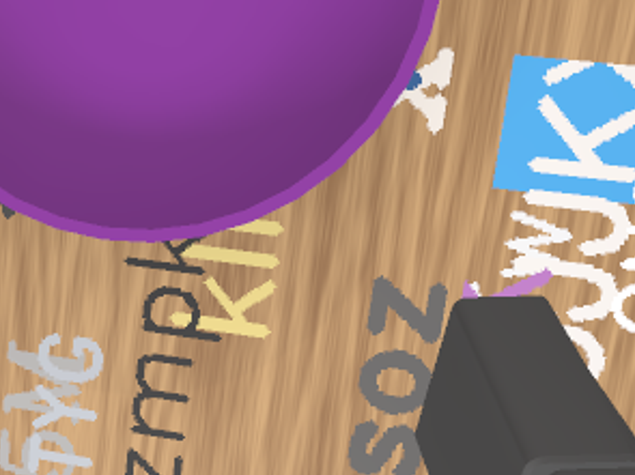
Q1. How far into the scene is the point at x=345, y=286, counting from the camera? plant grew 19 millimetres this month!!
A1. Roughly 224 millimetres

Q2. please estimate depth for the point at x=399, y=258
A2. Roughly 224 millimetres

